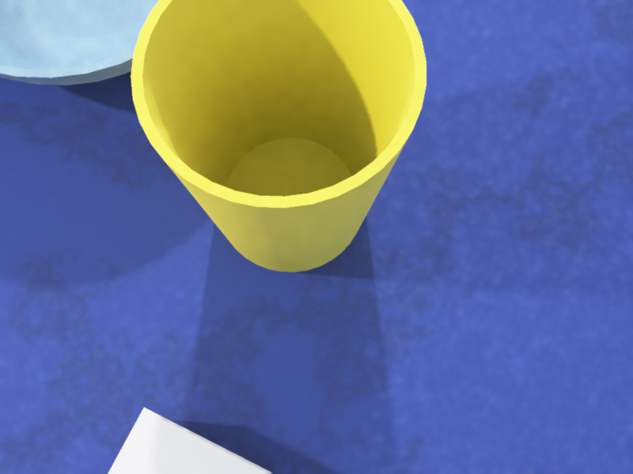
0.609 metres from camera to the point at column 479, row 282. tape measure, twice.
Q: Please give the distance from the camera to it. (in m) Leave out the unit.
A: 0.609
